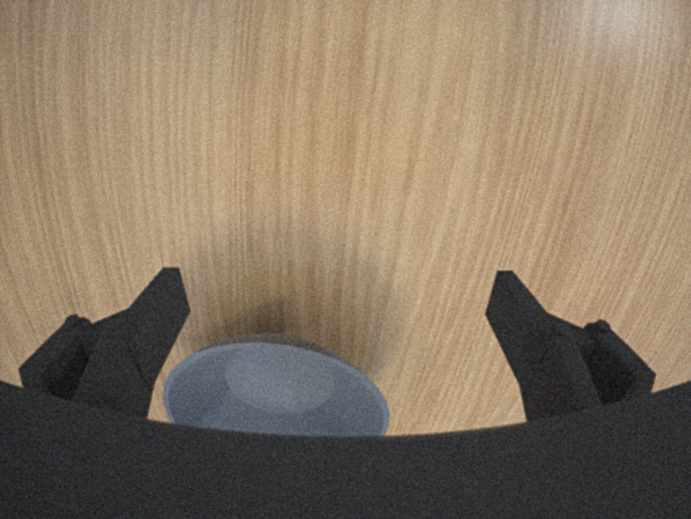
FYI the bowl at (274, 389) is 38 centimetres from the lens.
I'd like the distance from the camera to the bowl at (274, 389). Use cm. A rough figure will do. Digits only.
38
